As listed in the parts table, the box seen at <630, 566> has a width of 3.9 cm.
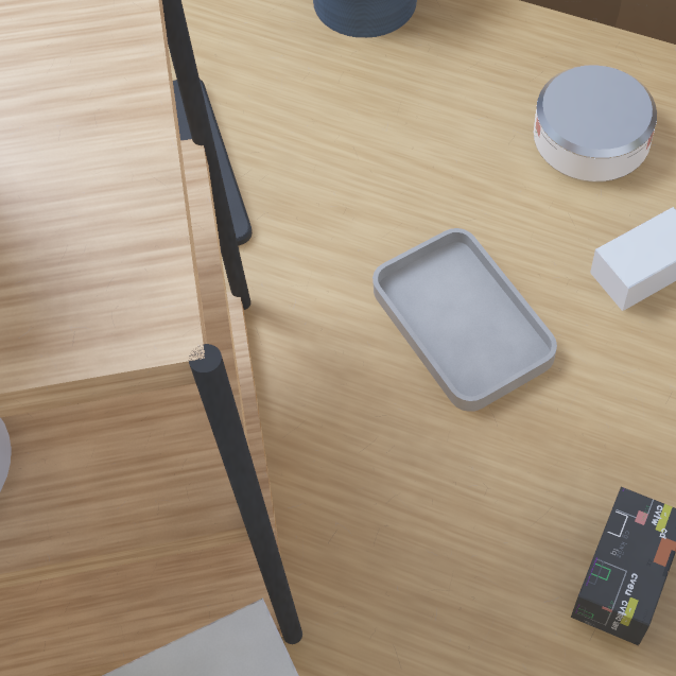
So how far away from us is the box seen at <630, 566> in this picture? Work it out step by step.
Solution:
Real size ≈ 3.9 cm (your figure)
Endpoints: (595, 552), (666, 580)
Size in the image = √((666 - 595)² + (580 - 552)²) = 76 px
Focal length ≈ 1200 px
Distance from the camera = focal length · real size / size in the image = 1200 · 3.9 / 76 = 61.6 cm
